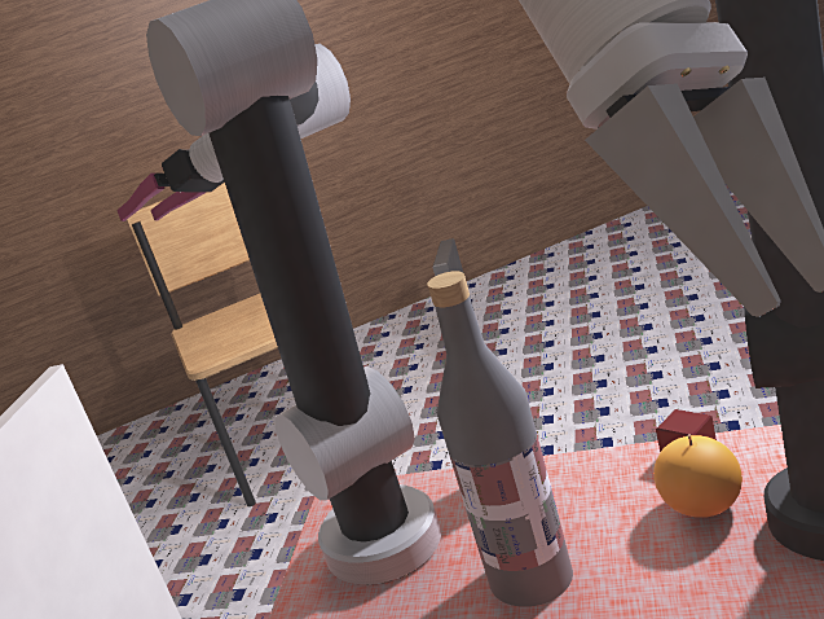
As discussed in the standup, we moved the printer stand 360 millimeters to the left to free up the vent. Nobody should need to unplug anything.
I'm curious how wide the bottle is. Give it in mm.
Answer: The width across the bottle works out to 73 millimeters.
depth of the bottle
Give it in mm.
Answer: The bottle has a depth from the camera of 742 millimeters.
